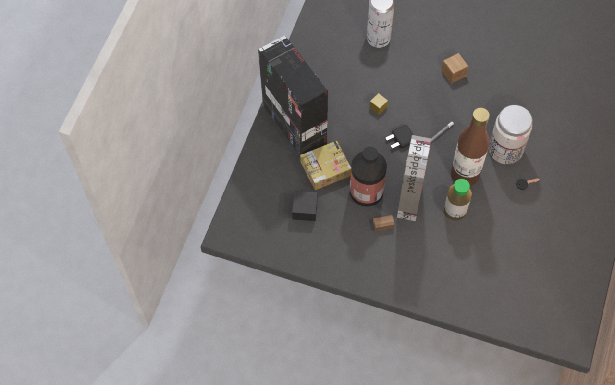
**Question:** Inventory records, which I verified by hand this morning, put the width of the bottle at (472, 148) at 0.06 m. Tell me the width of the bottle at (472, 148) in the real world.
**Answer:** 0.06 m

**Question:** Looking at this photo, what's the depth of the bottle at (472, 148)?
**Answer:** 2.05 m

